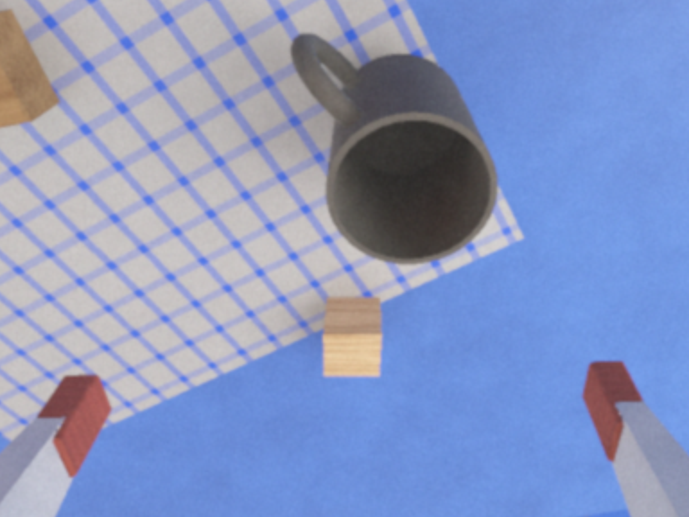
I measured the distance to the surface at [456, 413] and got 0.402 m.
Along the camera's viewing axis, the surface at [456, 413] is 0.402 m out.
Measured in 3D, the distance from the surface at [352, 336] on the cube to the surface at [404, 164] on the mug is 0.102 m.
